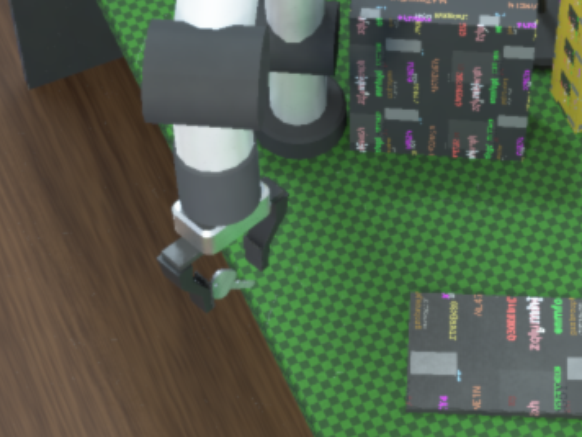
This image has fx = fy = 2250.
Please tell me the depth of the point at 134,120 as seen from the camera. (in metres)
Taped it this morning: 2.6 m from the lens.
2.6 m.
